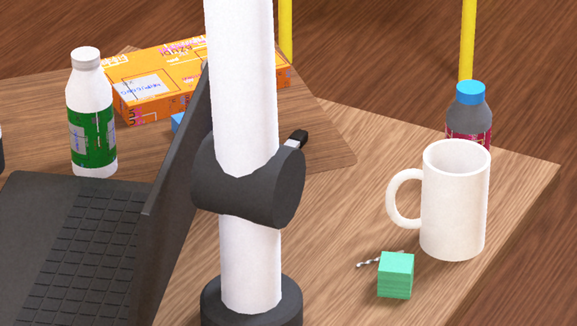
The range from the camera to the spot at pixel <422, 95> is 3.37 metres.
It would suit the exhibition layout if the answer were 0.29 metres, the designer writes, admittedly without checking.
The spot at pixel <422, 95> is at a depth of 3.37 metres.
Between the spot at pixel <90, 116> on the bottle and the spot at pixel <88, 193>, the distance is 0.08 metres.
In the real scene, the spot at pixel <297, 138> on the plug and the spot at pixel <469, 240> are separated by 0.27 metres, point to point.
